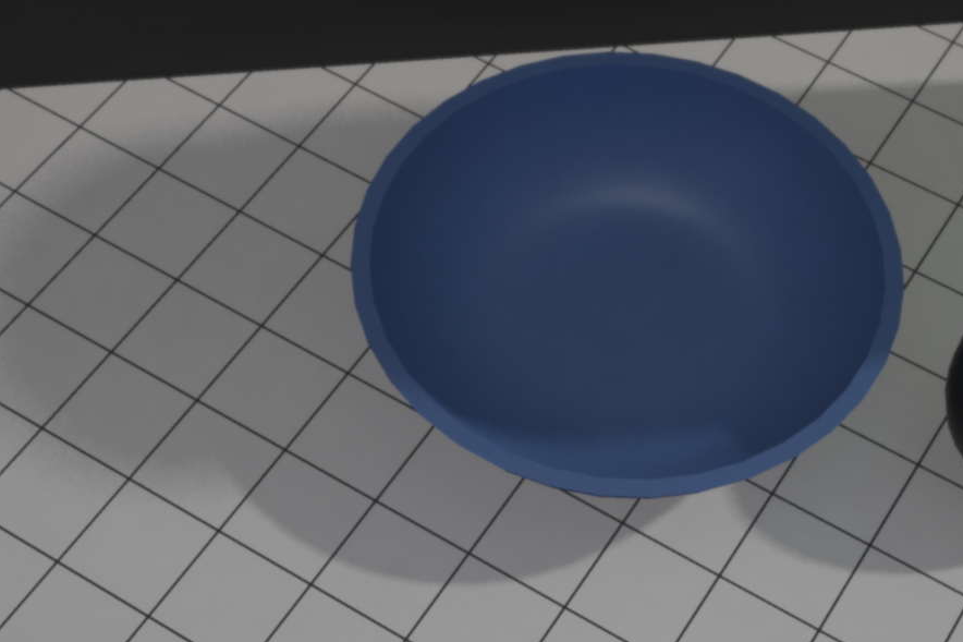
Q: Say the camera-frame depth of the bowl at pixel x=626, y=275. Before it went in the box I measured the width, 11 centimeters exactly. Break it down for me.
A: Real size ≈ 11.0 cm (given)
Opposite edges: (351, 263), (903, 287)
Size in the image = √((903 − 351)² + (287 − 263)²) = 553 px
Focal length ≈ 1920 px
Distance from the camera = focal length × real size ÷ size in the image = 1920 × 11.0 ÷ 553 = 38.2 cm
